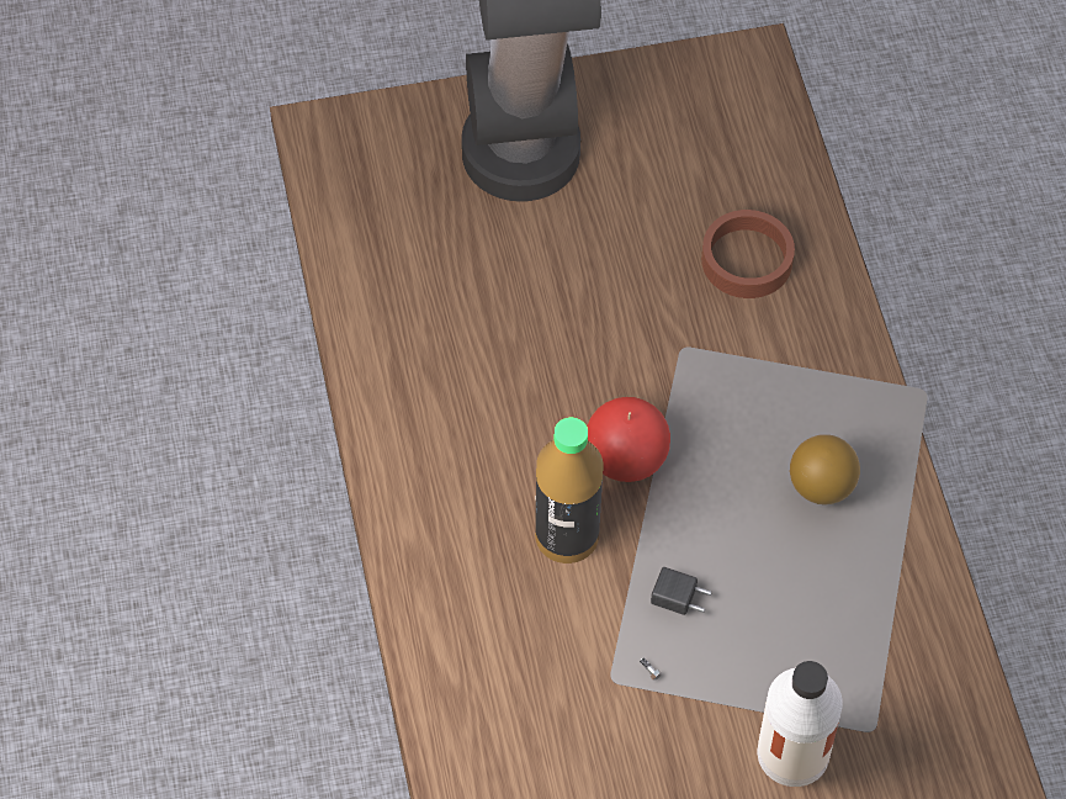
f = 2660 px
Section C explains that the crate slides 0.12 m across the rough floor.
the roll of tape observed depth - 2.7 m
